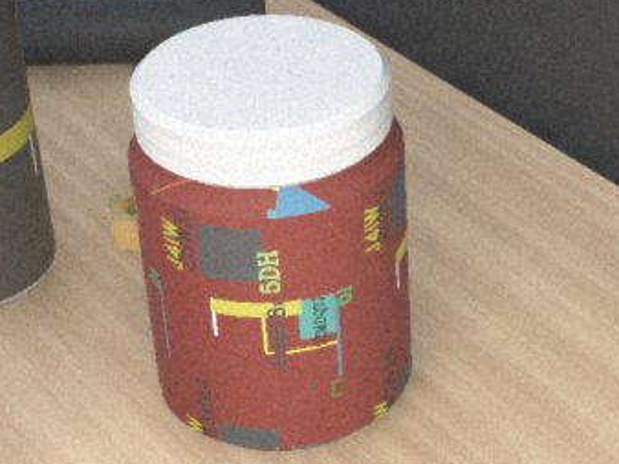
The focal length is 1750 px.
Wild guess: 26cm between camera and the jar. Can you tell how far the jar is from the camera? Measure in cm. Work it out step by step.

Physical span ≈ 10.7 cm
Edges: (247, 18), (307, 448)
Span in the image = sqrt((307 - 247)^2 + (448 - 18)^2) = 434 px
Distance = focal length * physical span / span in the image = 1750 * 10.7 / 434 = 43.1 cm
